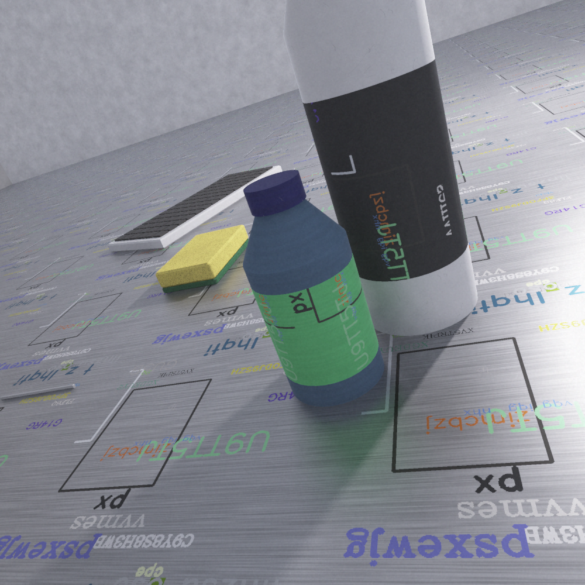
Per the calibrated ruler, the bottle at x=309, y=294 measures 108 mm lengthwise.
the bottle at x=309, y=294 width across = 46 mm
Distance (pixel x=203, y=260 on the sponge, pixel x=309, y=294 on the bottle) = 230 mm
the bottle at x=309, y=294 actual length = 108 mm
